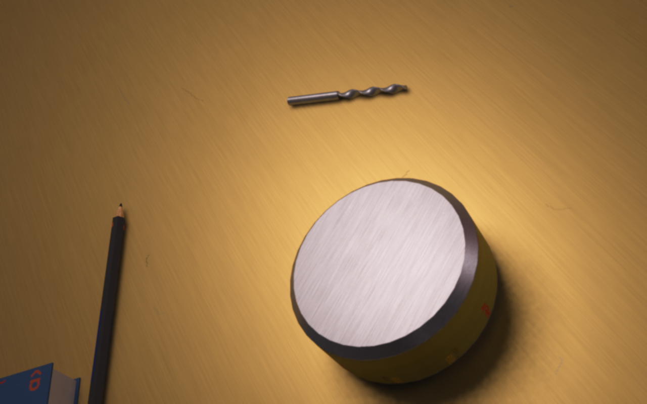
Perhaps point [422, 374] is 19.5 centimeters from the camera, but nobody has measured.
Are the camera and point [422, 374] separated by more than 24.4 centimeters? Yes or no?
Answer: Yes
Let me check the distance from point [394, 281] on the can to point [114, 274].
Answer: Around 18.6 centimeters
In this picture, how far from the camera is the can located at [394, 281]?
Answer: Around 34.4 centimeters
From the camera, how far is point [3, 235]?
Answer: Around 53.5 centimeters
